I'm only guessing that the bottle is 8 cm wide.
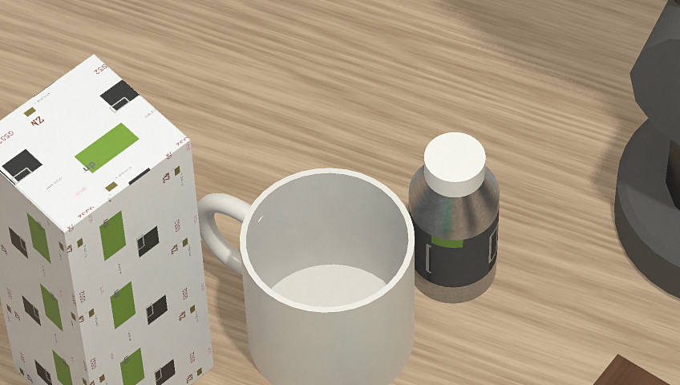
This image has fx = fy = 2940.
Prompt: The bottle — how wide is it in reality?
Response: About 4 cm

